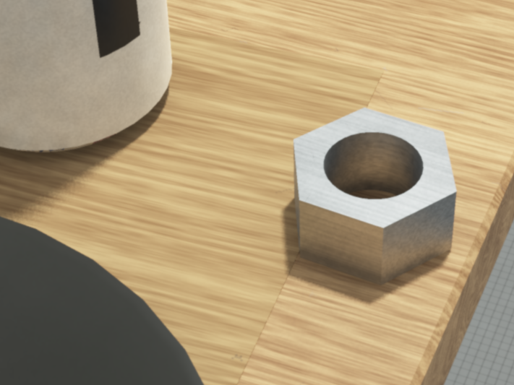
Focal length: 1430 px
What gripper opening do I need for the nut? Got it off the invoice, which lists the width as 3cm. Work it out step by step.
Real span: about 3.0 cm (given)
No estimate is needed, so the answer is 3.0 cm.
